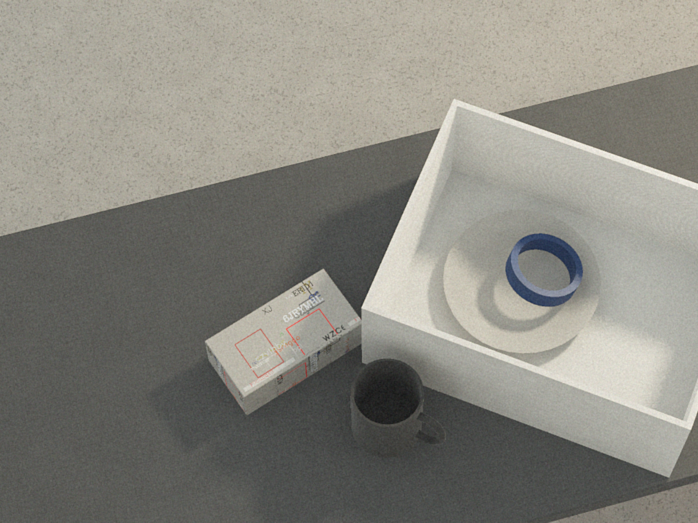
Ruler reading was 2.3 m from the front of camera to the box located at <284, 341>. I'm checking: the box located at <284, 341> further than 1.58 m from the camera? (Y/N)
Y.

